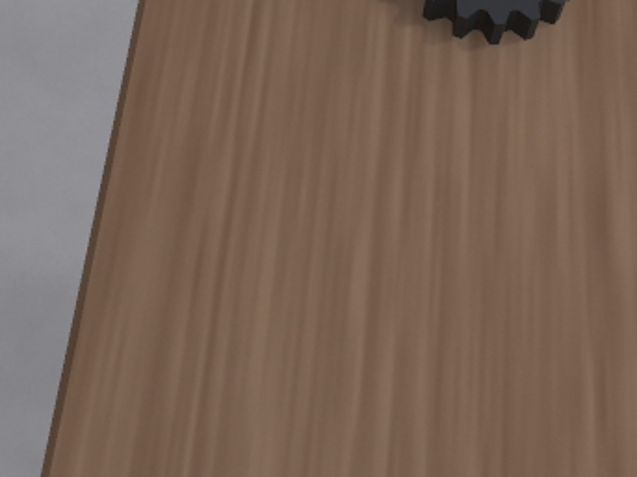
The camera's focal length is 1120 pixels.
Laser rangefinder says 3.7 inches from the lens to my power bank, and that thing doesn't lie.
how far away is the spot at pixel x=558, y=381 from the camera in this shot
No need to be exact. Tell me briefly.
The camera is 8 inches from the spot at pixel x=558, y=381.

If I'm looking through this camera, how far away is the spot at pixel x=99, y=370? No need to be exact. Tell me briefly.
It's 8 inches away.

